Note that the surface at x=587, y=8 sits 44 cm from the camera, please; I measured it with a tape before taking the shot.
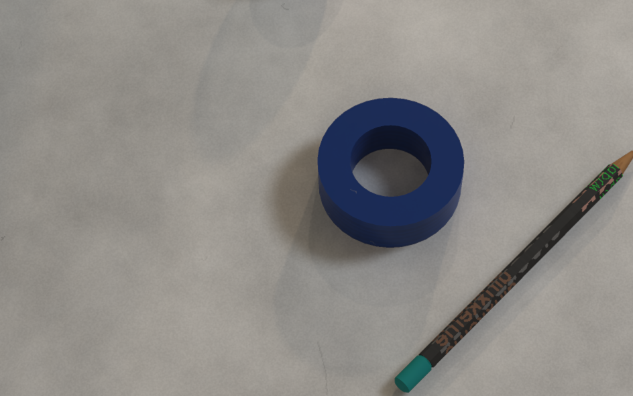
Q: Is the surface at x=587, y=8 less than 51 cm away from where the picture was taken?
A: yep
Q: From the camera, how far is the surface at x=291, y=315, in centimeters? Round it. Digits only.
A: 40
